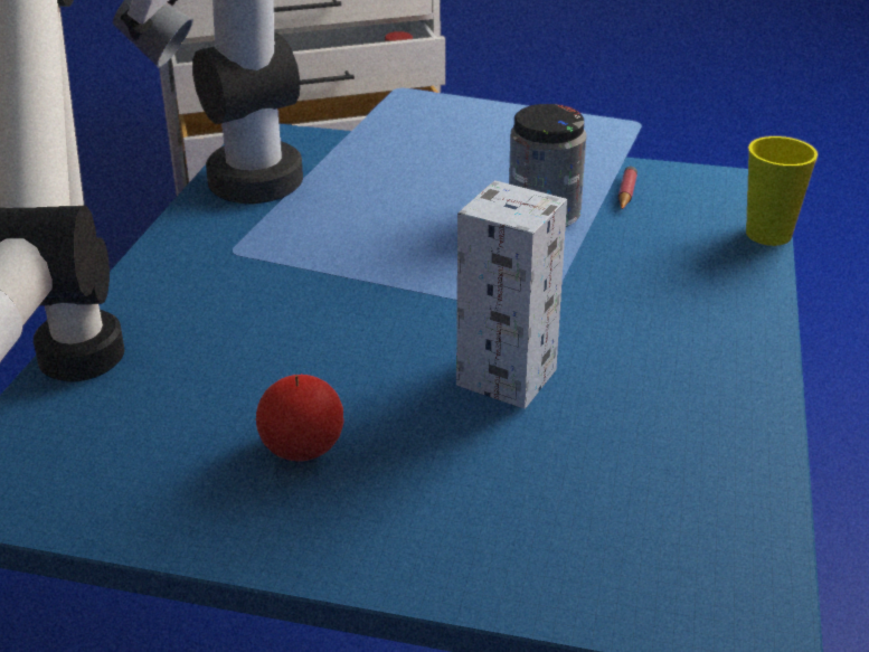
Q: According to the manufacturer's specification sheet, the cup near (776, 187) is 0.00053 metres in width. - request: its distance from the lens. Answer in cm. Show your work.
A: 0.00053 metres can't be right, so I'll go by the picture.
Physical span ~ 6.2 cm
Endpoints: (747, 185), (804, 196)
Apparent span = sqrt((804 - 747)**2 + (196 - 185)**2) = 58 px
Focal length ~ 1140 px
Depth = focal length * physical span / apparent span = 1140 * 6.2 / 58 = 121.9 cm
